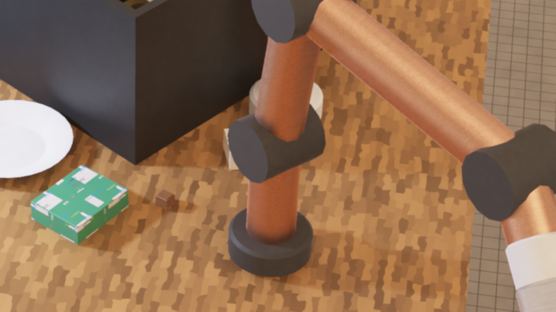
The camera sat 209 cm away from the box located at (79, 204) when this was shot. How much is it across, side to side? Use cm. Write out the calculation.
Depth ~ 209.0 cm (from the question)
Edge pixels: (48, 228), (110, 180)
Size in the image = sqrt((110 - 48)**2 + (228 - 180)**2) = 78 px
Focal length ~ 1810 px
Actual size = depth * size in the image / focal length = 209.0 * 78 / 1810 = 9.0 cm
